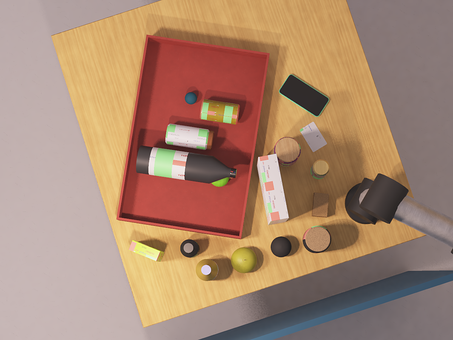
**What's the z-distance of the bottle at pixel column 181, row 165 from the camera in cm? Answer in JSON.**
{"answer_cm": 365}

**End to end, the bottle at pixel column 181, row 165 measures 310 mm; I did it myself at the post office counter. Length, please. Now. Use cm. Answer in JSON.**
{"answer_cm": 31}

